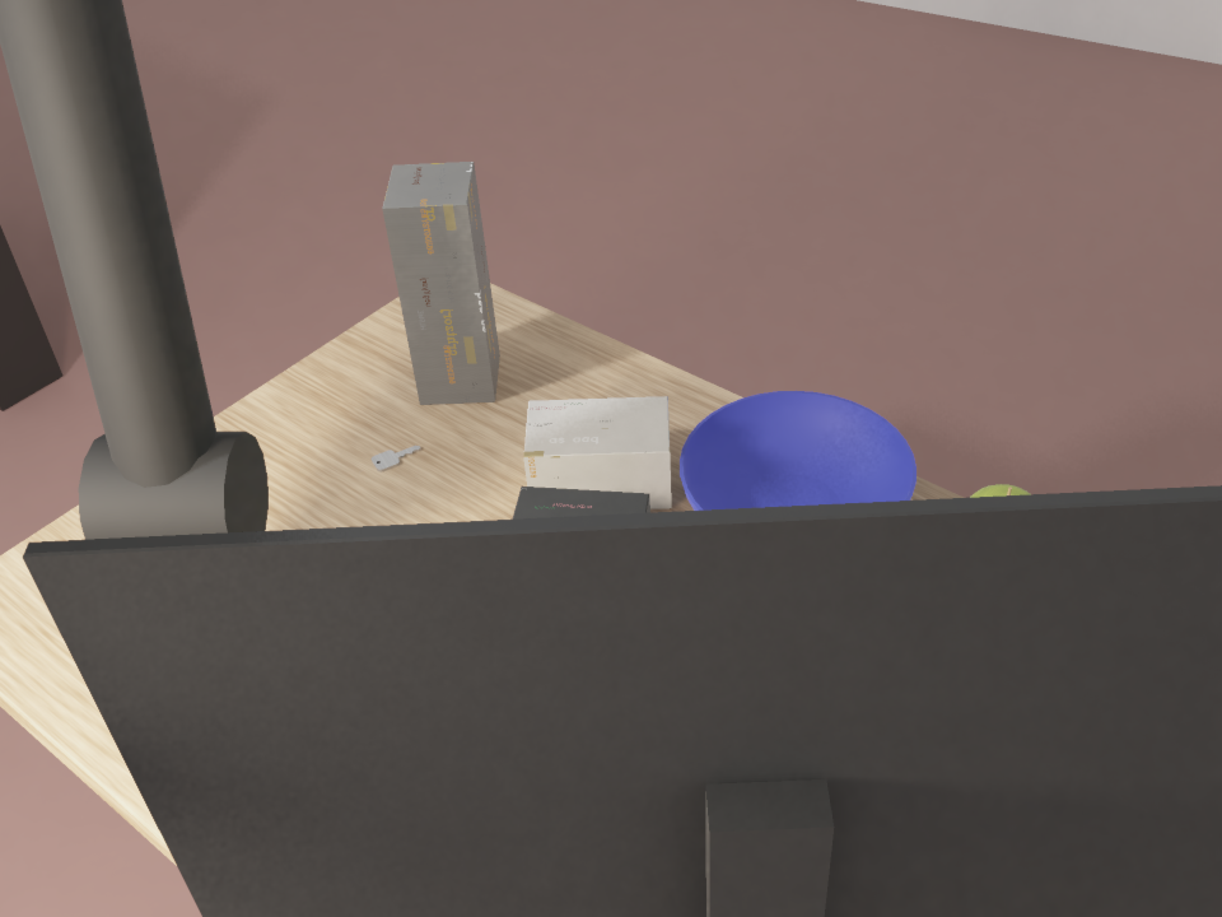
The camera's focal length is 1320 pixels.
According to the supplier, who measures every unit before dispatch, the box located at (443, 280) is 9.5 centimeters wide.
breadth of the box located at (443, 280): 9.5 centimeters
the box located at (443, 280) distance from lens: 134 centimeters
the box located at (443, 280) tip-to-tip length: 26 centimeters
